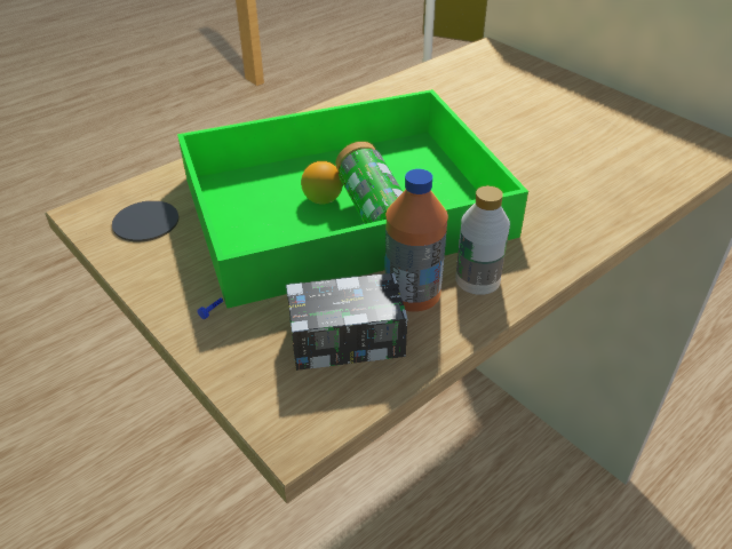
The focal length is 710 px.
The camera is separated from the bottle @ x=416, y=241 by 30.7 inches.
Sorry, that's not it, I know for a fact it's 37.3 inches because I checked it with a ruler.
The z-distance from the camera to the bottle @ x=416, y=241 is 37.3 inches.
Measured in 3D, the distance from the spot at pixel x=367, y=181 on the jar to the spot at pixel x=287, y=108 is 113.8 inches.
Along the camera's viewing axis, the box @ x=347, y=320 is 36 inches out.
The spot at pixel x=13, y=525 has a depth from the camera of 79.5 inches.
